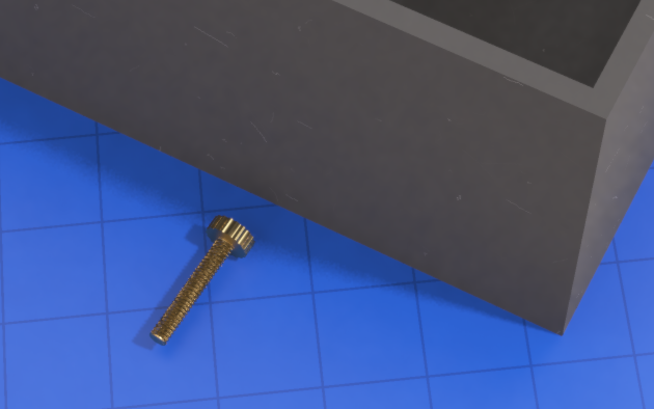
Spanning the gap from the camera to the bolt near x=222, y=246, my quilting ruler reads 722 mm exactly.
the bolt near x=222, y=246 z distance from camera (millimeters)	722
